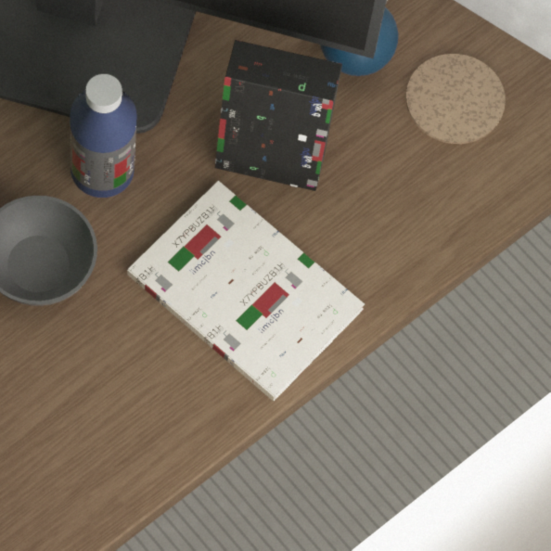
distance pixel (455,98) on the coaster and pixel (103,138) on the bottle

35 cm.

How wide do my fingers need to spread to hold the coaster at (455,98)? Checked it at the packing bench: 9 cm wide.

9 cm.

